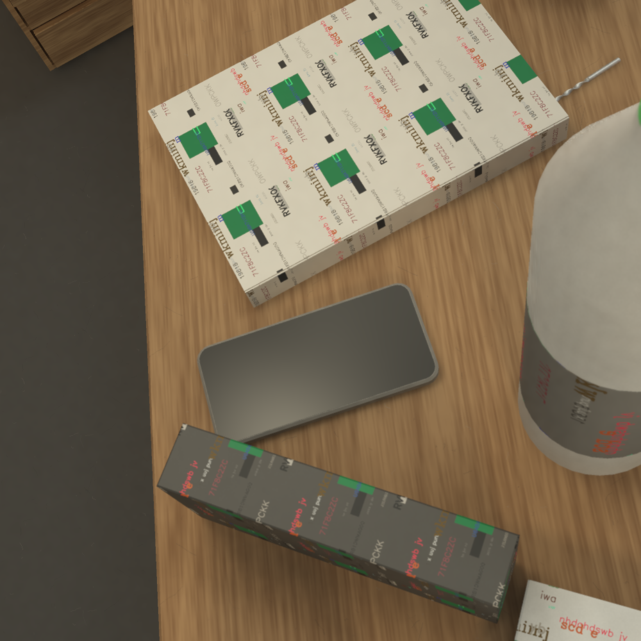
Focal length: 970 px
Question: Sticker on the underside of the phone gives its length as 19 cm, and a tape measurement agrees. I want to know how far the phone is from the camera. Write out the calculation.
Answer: True size = 19.0 cm, as given
Edge pixels: (207, 402), (425, 329)
Size in pixels = sqrt((425 - 207)**2 + (402 - 329)**2) = 230 px
Distance from the camera = focal length * true size / size in pixels = 970 * 19.0 / 230 = 80.1 cm
